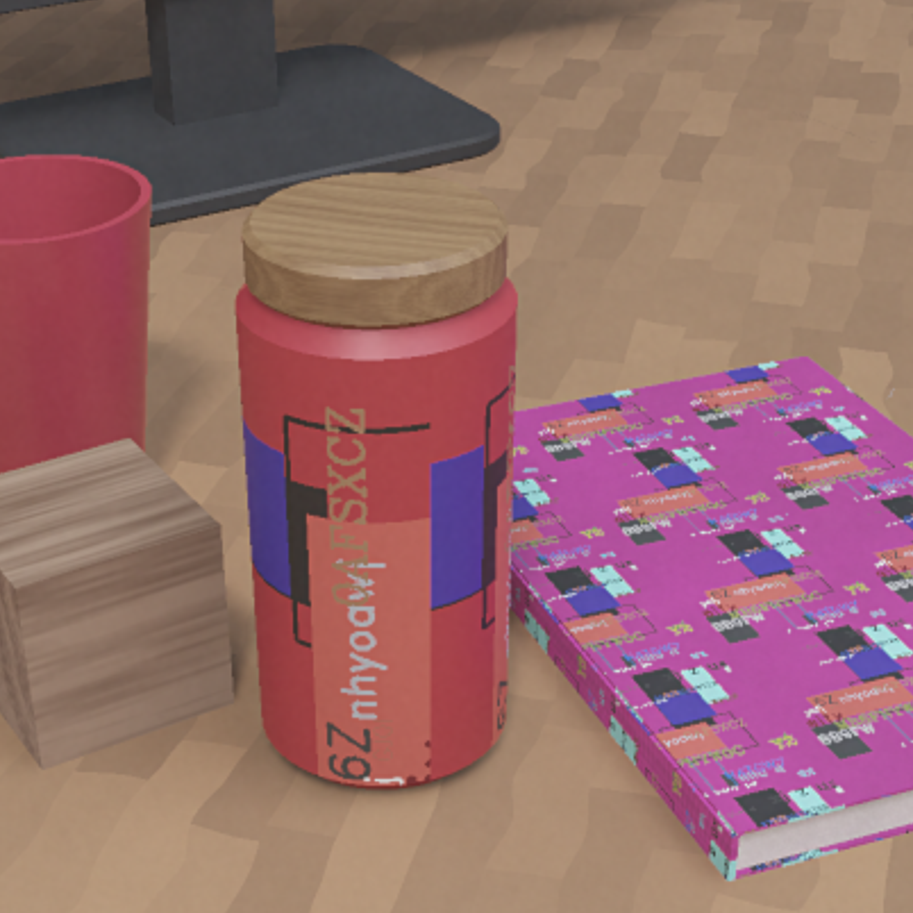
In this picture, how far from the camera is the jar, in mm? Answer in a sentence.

The jar has a depth from the camera of 440 mm.

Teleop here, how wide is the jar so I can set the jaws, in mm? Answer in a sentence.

The width of the jar is 64 mm.

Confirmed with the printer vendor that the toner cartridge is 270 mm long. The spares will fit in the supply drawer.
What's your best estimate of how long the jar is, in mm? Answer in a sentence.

Along its longest axis, the jar measures 154 mm.

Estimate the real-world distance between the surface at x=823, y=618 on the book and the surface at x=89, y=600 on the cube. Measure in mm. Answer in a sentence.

Between the surface at x=823, y=618 on the book and the surface at x=89, y=600 on the cube, the distance is 205 mm.

